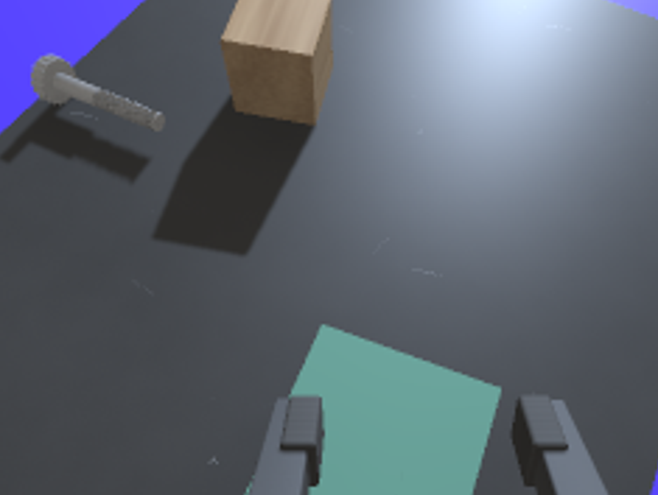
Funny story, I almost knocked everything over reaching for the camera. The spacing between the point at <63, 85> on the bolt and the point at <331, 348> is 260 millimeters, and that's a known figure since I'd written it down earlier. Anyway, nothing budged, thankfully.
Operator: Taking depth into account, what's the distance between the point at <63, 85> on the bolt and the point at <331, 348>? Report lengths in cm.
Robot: It comes to 26 cm.
